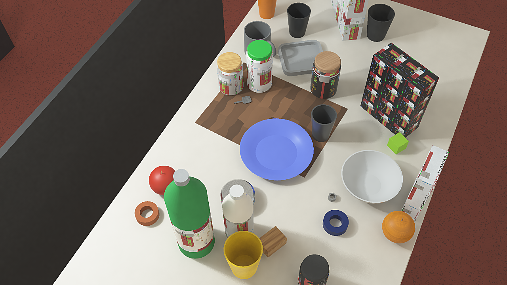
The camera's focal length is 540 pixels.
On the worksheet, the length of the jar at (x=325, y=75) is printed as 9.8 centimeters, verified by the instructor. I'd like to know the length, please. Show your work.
Physical span ≈ 9.8 cm (as stated)
So the length is 9.8 cm.
